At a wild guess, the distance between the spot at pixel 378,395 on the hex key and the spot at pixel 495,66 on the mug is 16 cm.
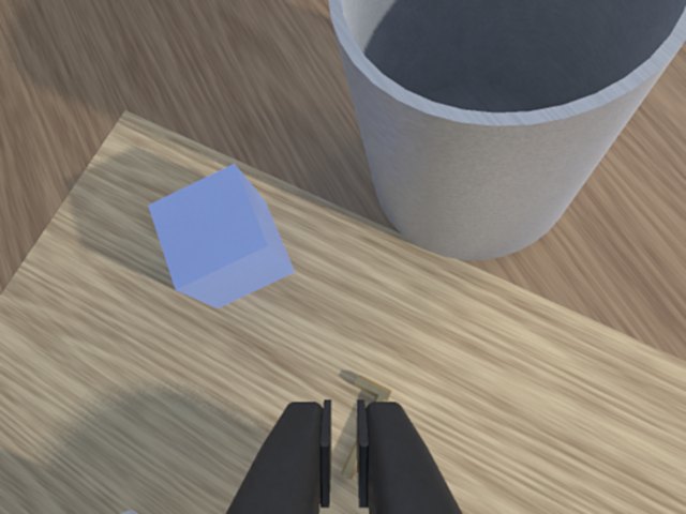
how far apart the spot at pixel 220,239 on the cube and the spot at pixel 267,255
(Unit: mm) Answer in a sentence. Measured point to point, the spot at pixel 220,239 on the cube and the spot at pixel 267,255 are 18 millimetres apart.
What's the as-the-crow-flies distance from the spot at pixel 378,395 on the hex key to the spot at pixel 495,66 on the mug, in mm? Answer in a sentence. Measured point to point, the spot at pixel 378,395 on the hex key and the spot at pixel 495,66 on the mug are 139 millimetres apart.
